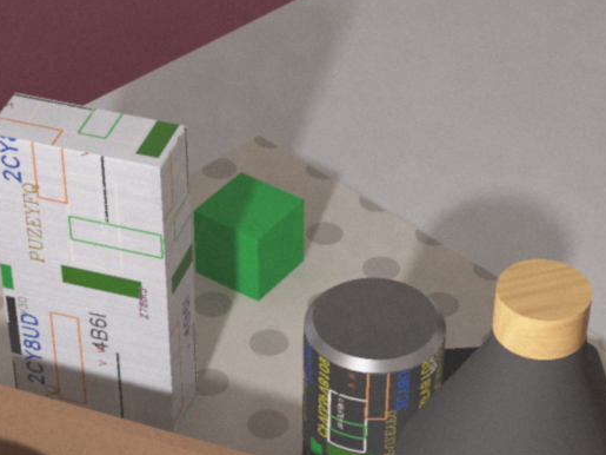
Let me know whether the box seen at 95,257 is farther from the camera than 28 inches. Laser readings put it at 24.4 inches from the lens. no
